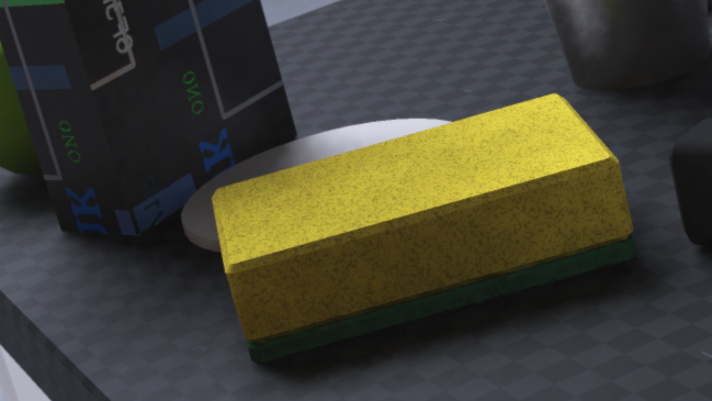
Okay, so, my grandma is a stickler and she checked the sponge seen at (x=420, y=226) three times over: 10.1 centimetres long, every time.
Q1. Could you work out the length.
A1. The true length of the sponge seen at (x=420, y=226), not its pixel size, is 10.1 centimetres.

